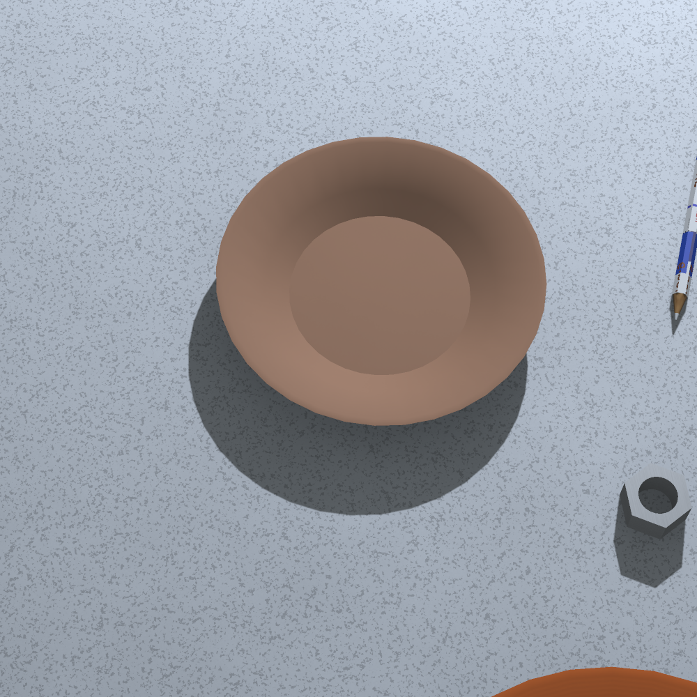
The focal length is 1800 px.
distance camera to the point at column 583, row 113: 0.86 m
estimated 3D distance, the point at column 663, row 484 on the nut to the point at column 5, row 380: 0.29 m
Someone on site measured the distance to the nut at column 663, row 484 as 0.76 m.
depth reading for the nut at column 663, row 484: 0.76 m
